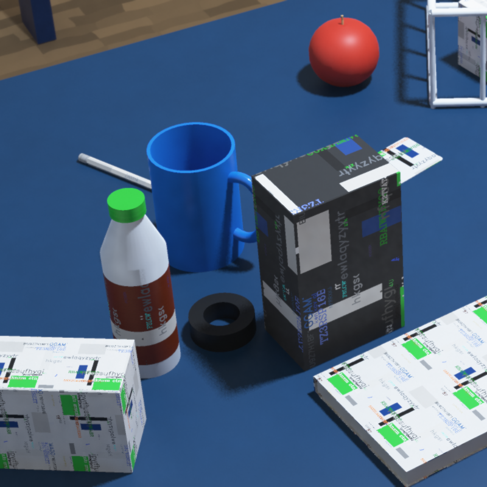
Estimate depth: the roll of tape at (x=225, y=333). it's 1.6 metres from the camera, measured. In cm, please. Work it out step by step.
Distance from the camera = 160.0 cm (as stated)
Answer: 160.0 cm
